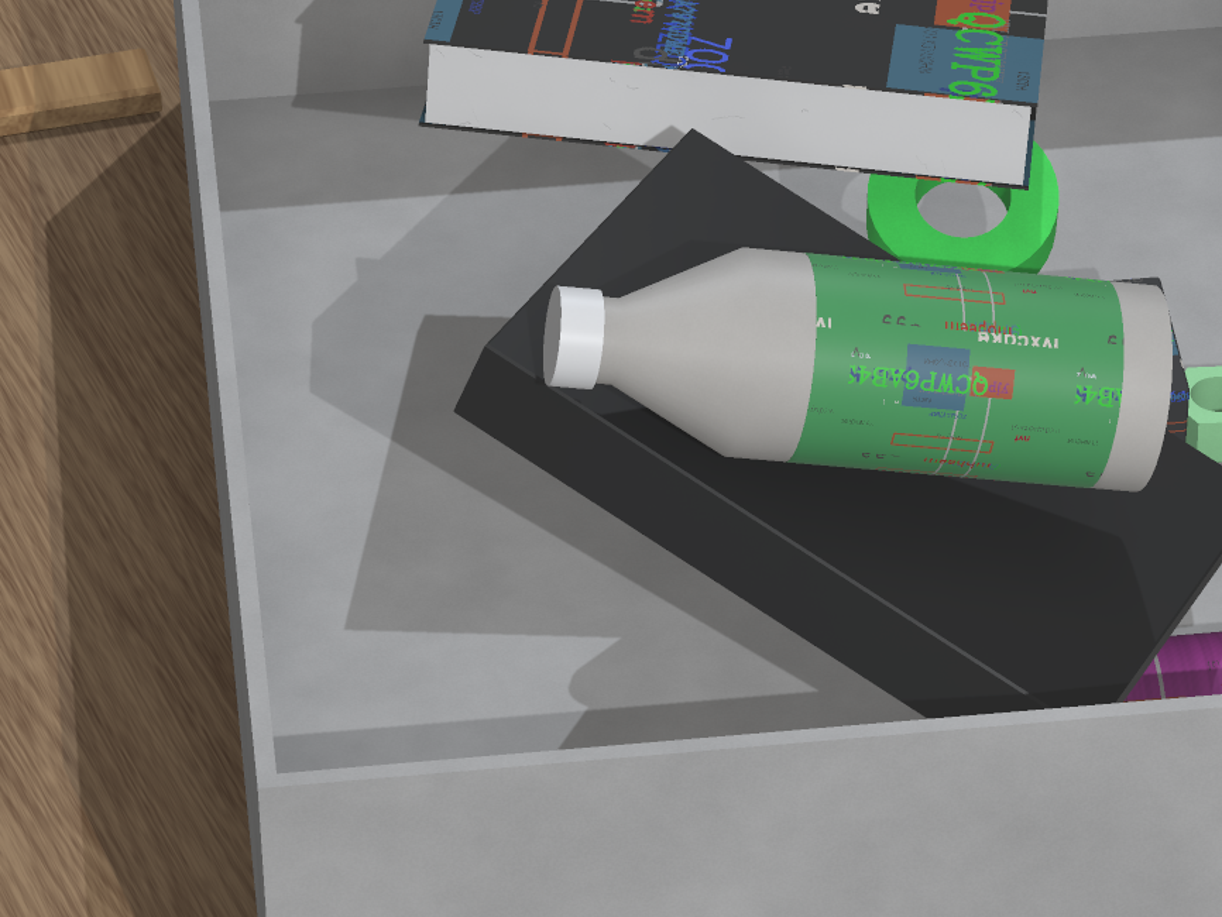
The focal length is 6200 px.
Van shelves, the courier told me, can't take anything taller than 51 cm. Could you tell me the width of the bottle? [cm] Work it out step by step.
Distance ≈ 185.3 cm
Endpoints: (848, 466), (867, 258)
Span in the image = √((867 − 848)² + (466 − 258)²) = 209 px
Actual span = distance × span in the image / focal length = 185.3 × 209 / 6200 = 6.2 cm
